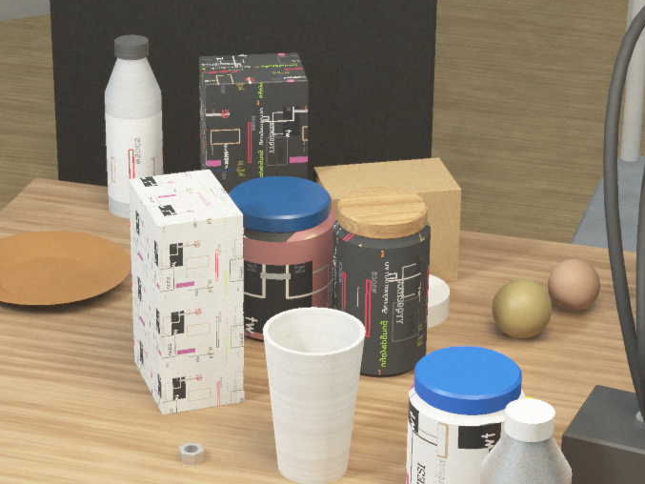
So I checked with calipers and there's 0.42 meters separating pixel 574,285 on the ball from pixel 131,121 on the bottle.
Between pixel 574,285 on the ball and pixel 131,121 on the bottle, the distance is 0.42 meters.
